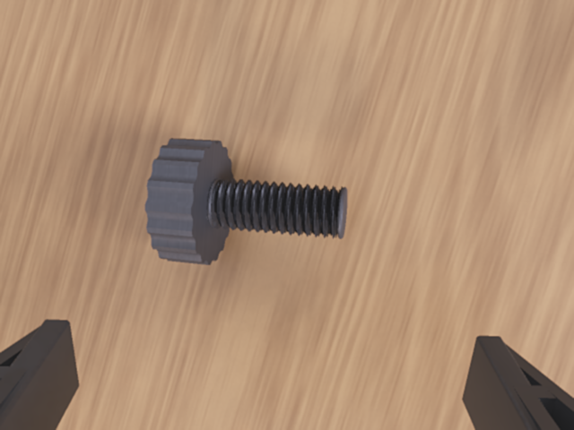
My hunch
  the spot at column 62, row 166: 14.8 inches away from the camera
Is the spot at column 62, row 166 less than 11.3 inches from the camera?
Yep.
